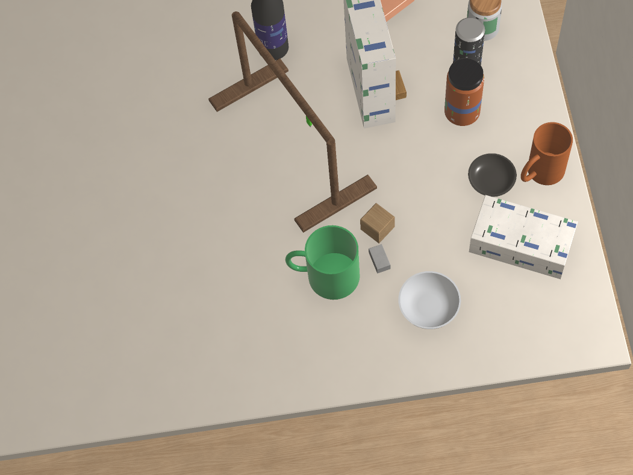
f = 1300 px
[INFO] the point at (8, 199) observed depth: 2.4 metres.
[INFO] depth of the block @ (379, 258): 2.3 metres.
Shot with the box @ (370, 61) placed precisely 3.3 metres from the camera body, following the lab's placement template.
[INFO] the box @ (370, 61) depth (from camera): 3.3 metres.
